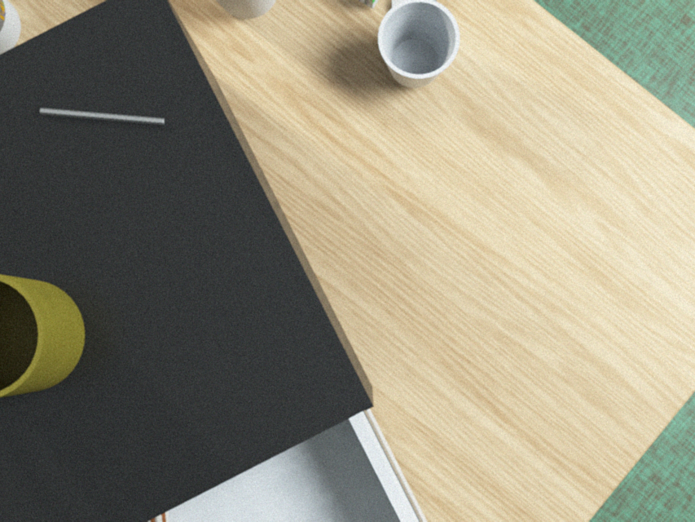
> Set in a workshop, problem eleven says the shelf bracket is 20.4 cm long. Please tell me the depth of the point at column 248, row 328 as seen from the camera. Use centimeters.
67.4 cm
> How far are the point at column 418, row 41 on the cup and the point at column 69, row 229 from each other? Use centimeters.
39.3 cm
